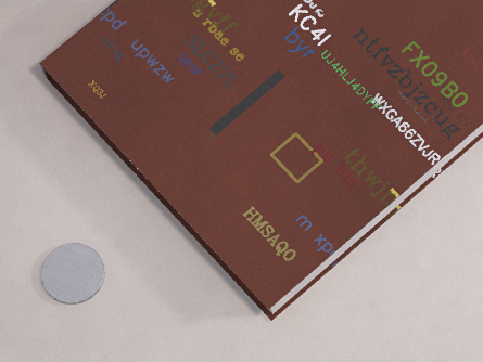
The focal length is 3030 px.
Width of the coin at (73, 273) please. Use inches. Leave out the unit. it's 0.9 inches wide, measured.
0.9
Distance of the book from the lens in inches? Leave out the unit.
44.6
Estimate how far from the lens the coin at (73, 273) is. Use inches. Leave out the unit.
43.8
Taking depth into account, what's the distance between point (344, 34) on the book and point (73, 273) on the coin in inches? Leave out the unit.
5.3
